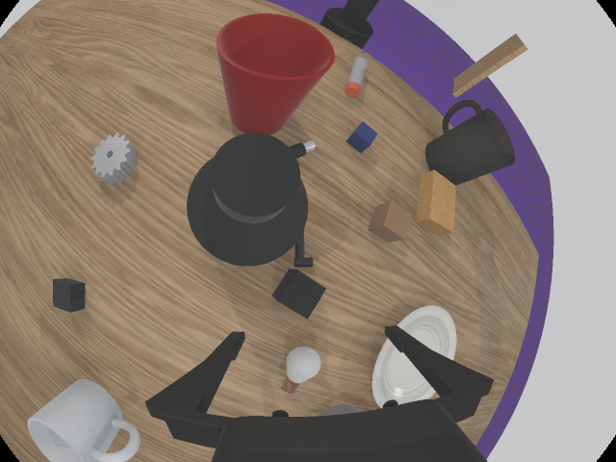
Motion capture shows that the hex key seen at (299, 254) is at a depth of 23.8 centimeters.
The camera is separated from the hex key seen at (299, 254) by 23.8 centimeters.
